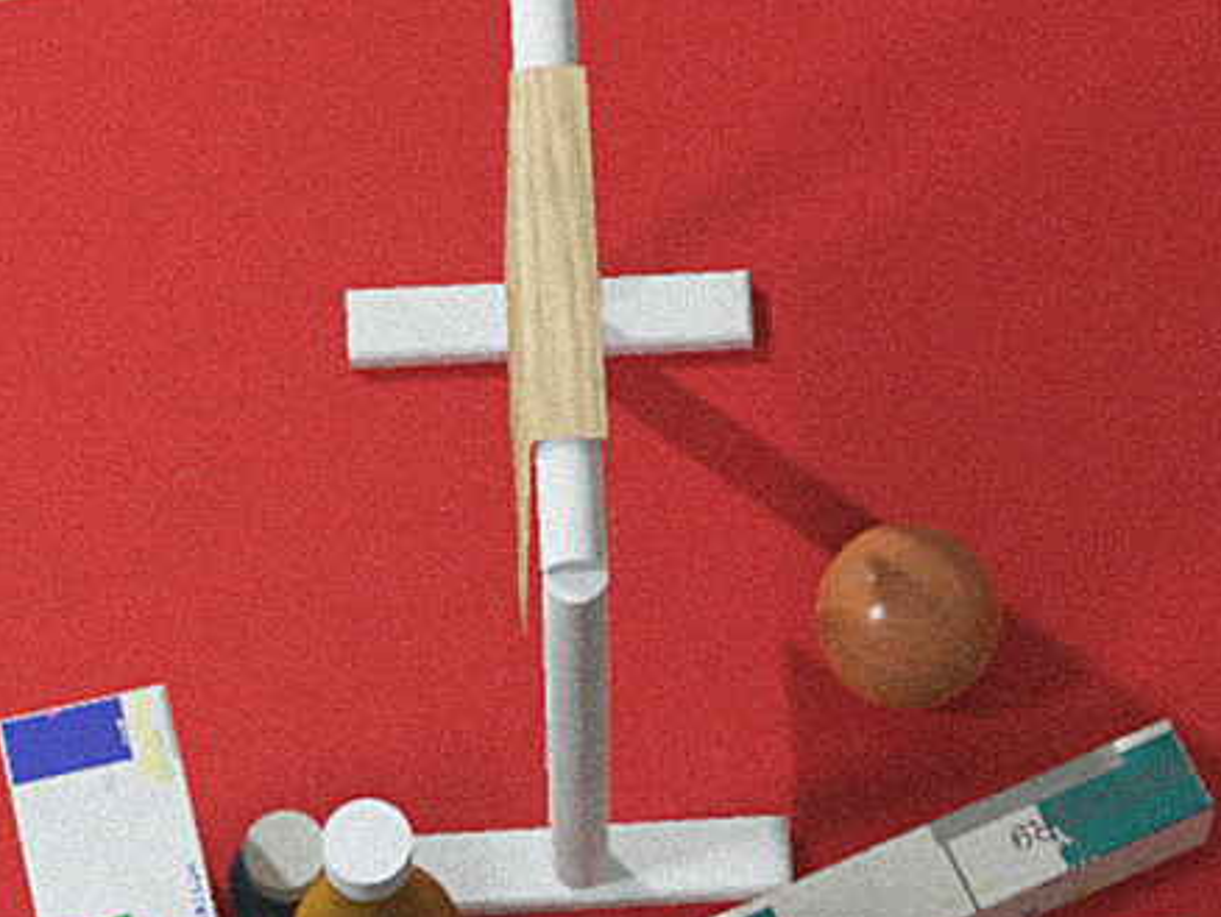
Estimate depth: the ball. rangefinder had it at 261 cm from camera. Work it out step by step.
Depth = 261.0 cm, as given
Answer: 261.0 cm
